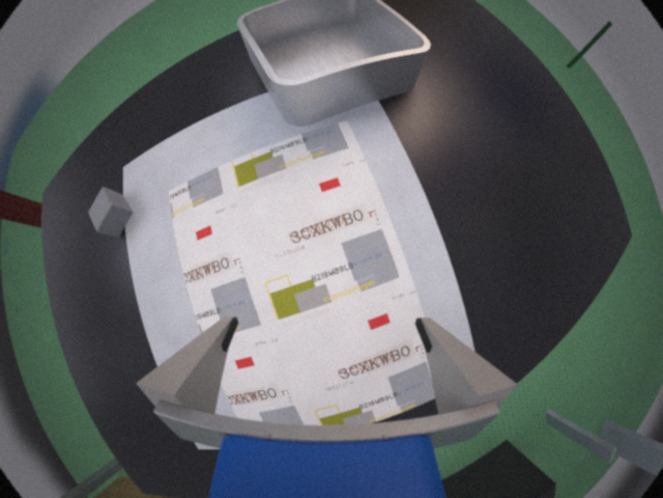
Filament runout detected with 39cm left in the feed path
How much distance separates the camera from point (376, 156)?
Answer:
I'd estimate 23cm.
